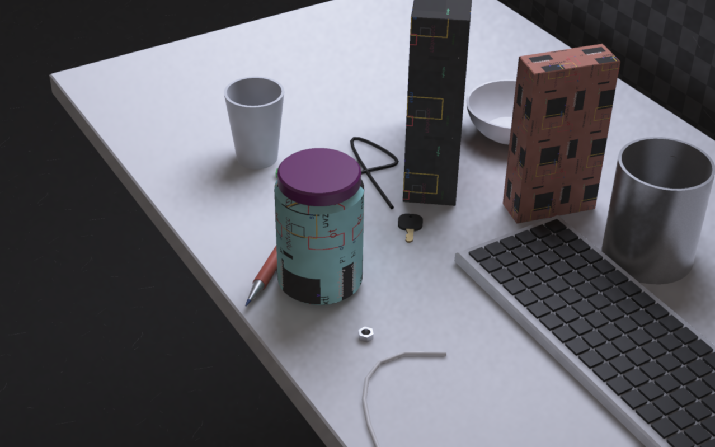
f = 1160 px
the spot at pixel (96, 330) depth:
213 cm.
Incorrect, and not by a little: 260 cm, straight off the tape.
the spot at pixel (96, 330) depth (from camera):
260 cm.
